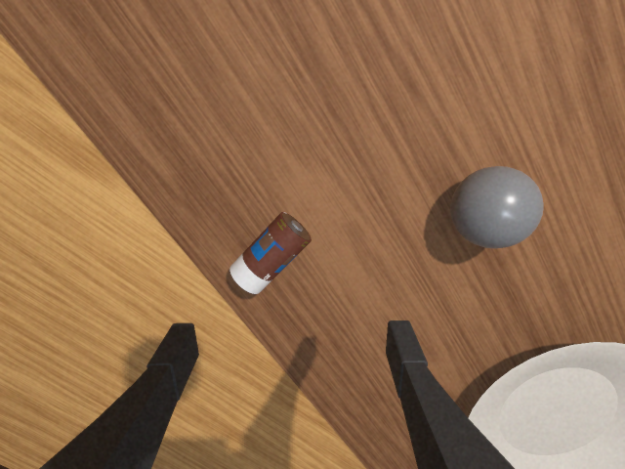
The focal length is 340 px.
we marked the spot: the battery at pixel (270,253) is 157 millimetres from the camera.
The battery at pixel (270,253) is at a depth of 157 millimetres.
